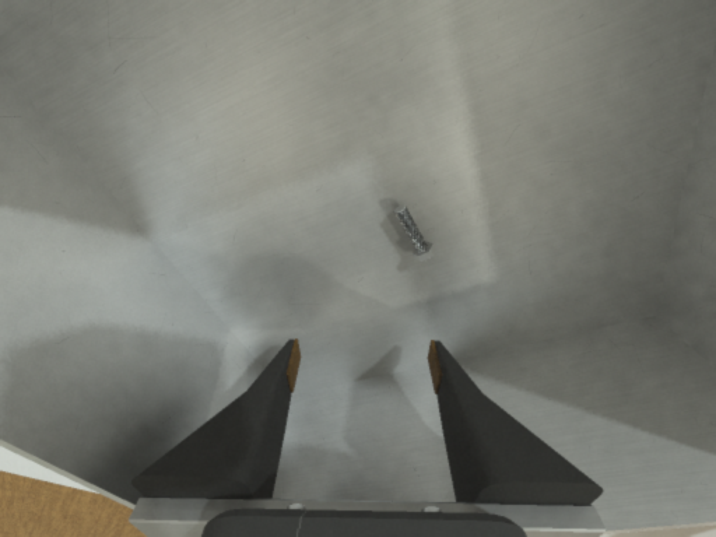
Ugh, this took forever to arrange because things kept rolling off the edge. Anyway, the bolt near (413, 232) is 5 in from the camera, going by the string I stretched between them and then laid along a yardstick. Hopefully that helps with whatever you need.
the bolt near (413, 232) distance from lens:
5 in.
